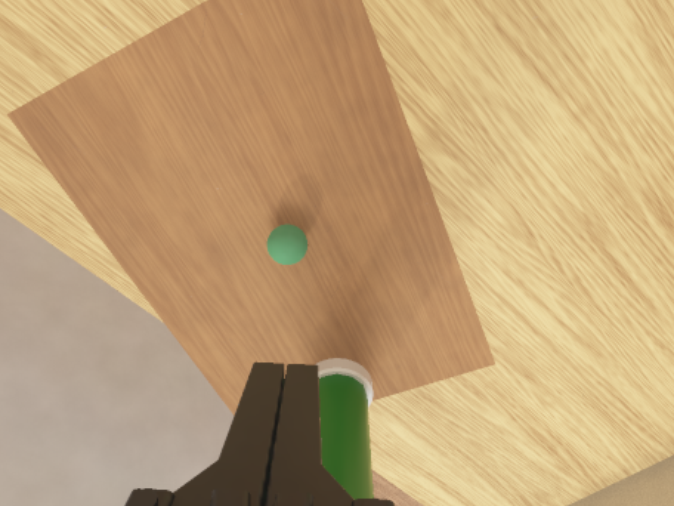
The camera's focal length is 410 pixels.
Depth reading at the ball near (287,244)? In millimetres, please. 407 millimeters
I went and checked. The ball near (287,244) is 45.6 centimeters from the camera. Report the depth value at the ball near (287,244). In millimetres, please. 456 millimeters
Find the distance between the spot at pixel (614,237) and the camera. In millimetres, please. 492 millimeters
